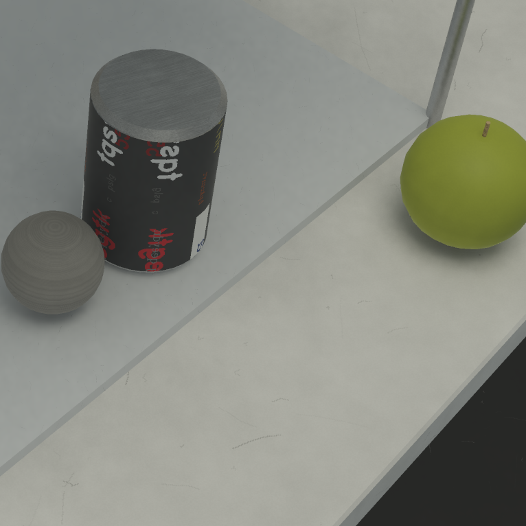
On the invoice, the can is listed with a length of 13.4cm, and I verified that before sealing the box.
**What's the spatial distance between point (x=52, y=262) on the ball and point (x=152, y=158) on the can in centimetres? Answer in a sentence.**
The direct distance between point (x=52, y=262) on the ball and point (x=152, y=158) on the can works out to 8.2cm.

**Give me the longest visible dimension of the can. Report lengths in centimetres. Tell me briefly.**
The overall length of the can works out to 13.4cm.

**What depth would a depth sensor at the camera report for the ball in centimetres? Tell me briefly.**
The ball is at a depth of 90.6cm.

